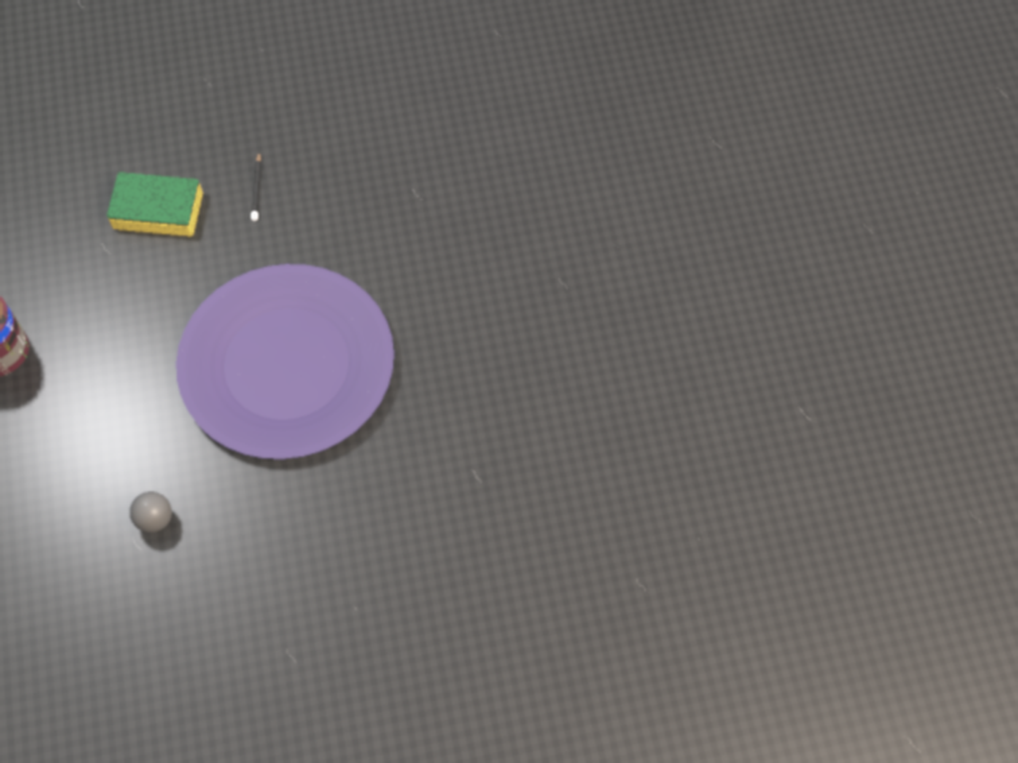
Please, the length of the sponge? It measures roughly 0.1 metres.
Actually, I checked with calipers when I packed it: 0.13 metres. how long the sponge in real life It's 0.13 metres.
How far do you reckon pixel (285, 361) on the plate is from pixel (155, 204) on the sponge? I get 0.33 metres.
